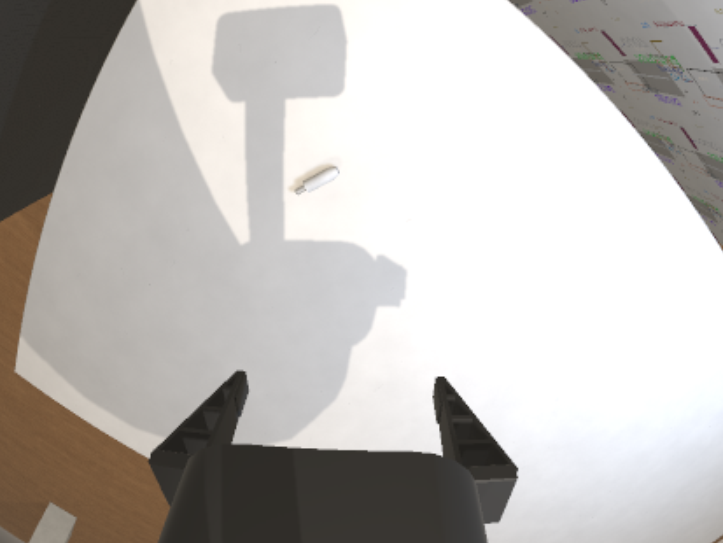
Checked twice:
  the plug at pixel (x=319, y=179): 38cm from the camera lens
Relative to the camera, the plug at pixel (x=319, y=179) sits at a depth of 38cm.
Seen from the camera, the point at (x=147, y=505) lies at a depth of 211cm.
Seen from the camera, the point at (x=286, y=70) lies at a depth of 35cm.
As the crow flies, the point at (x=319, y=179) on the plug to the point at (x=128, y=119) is 20cm.
